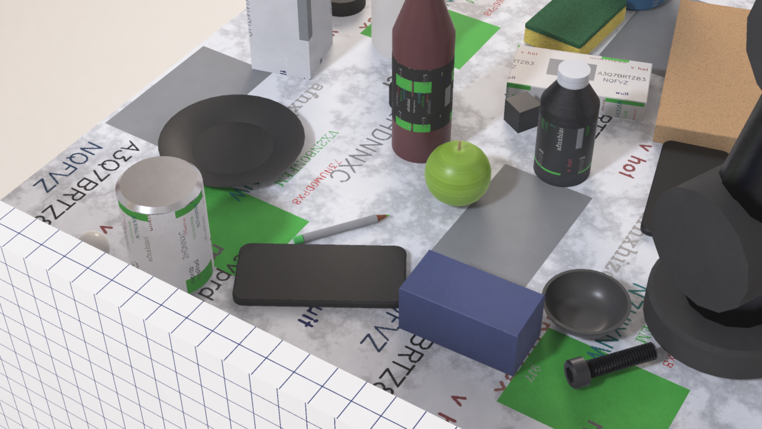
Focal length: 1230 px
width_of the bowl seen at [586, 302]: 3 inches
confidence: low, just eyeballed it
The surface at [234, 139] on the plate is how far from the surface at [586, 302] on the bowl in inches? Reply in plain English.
Straight-line distance, the surface at [586, 302] on the bowl to the surface at [234, 139] on the plate: 15.8 inches.
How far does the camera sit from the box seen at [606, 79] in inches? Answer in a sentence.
Measured from the camera, the box seen at [606, 79] is 50.9 inches away.
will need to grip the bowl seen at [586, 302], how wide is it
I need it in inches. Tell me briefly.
The width of the bowl seen at [586, 302] is 2.9 inches.
